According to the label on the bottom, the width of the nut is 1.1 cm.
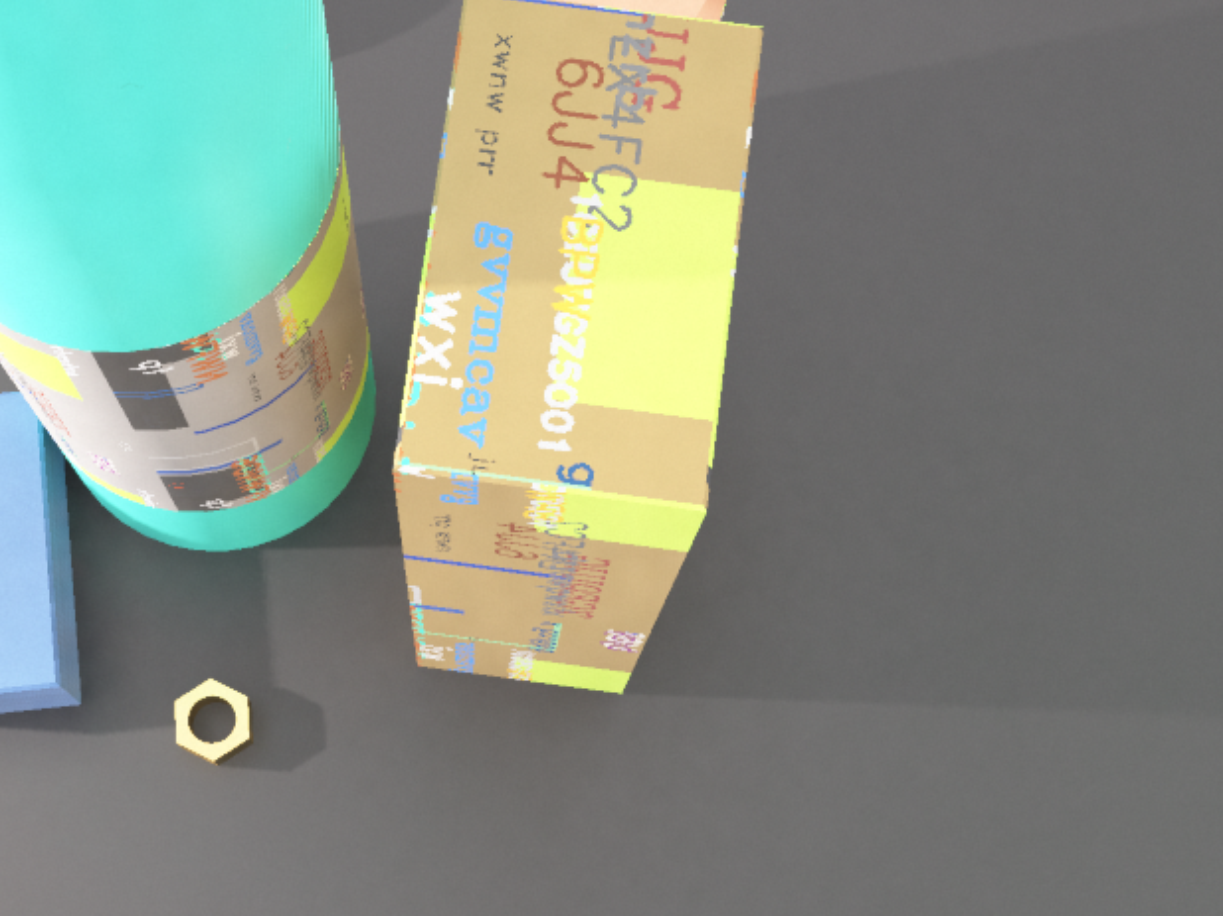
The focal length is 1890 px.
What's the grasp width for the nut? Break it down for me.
Actual size = 1.1 cm (from the question)
No estimate is needed, so the answer is 1.1 cm.
